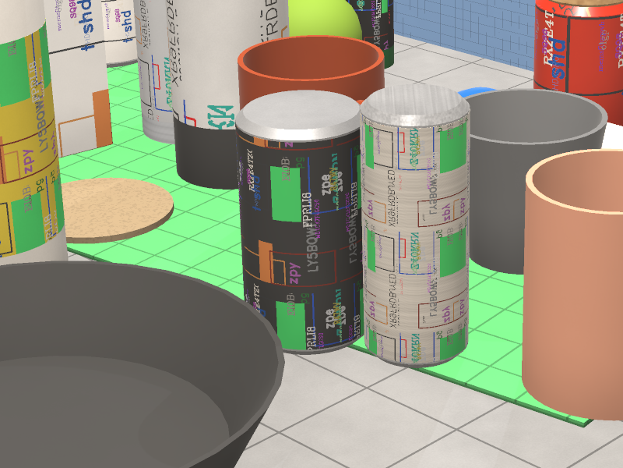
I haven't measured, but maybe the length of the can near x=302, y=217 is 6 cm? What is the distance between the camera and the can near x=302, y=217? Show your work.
Actual size ≈ 13.4 cm
Edges: (297, 90), (301, 354)
Apparent size = √((301 − 297)² + (354 − 90)²) = 264 px
Focal length ≈ 1750 px
Depth = focal length × actual size / apparent size = 1750 × 13.4 / 264 = 88.8 cm
